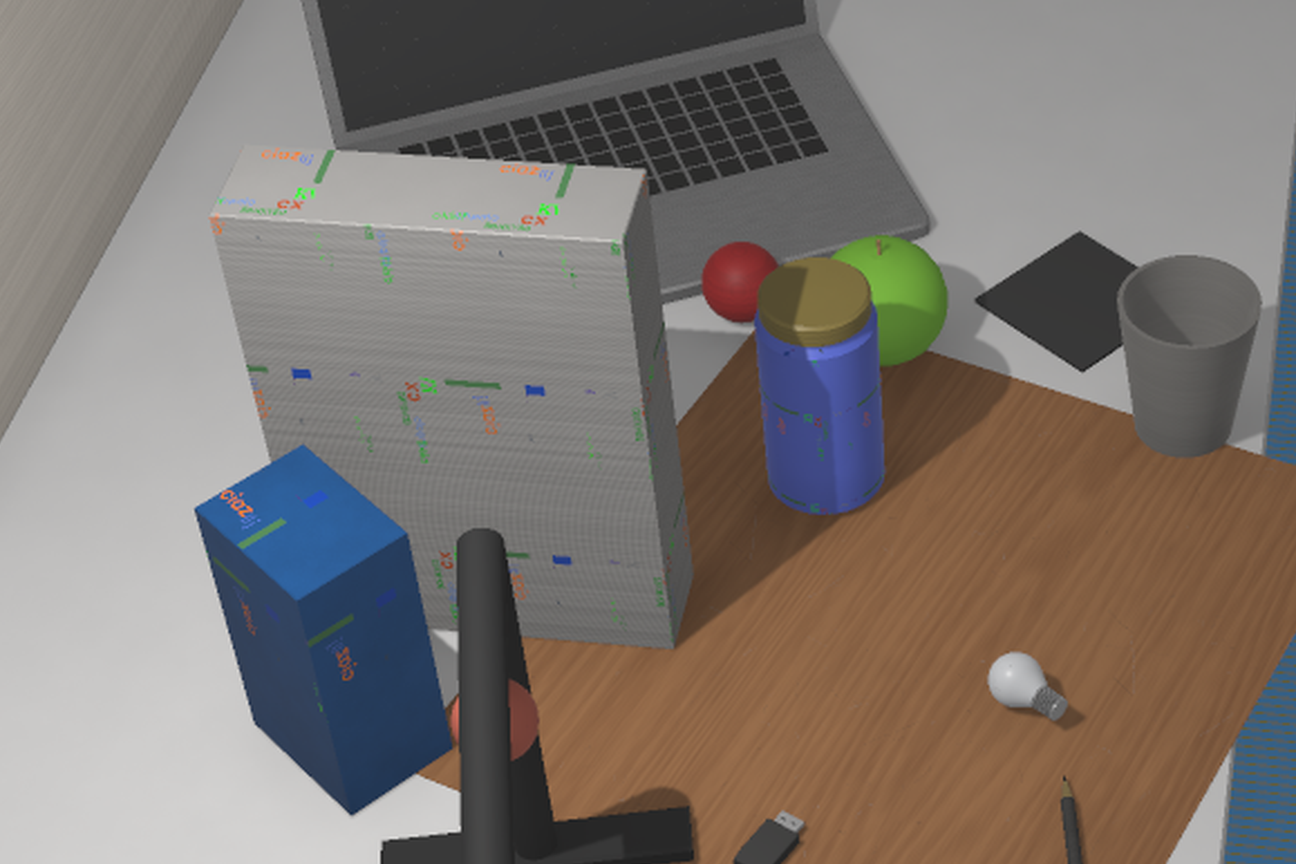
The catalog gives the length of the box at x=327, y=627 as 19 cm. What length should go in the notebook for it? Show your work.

Actual span = 19.0 cm (your figure)
Answer: 19.0 cm
